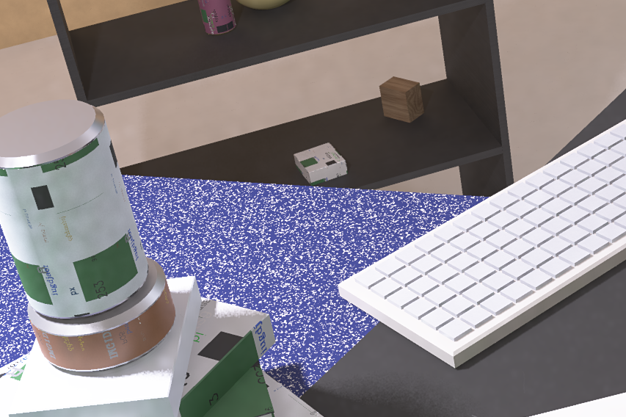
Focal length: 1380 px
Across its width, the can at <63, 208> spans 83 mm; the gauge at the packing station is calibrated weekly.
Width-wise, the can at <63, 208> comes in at 83 mm.
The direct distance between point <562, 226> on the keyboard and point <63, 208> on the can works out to 467 mm.
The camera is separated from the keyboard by 1175 mm.
